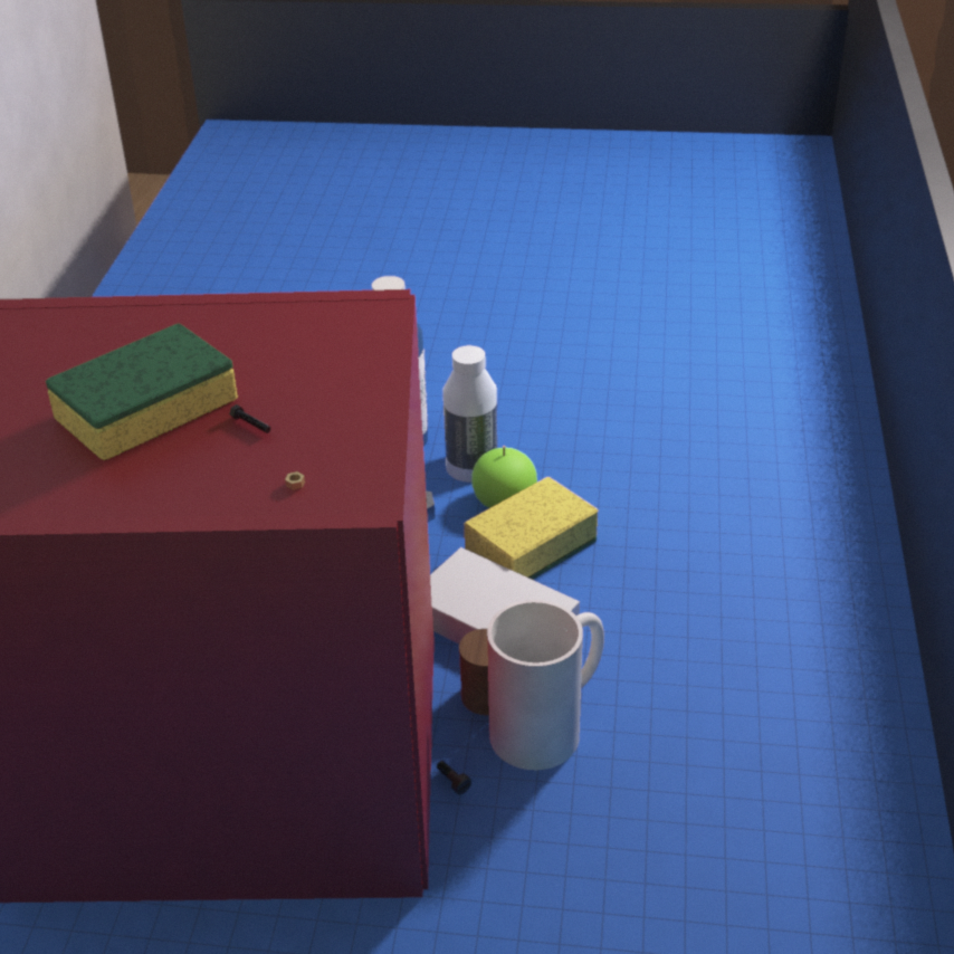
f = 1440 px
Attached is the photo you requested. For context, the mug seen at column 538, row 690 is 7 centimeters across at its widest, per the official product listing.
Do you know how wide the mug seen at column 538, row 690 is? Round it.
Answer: 7 centimeters.
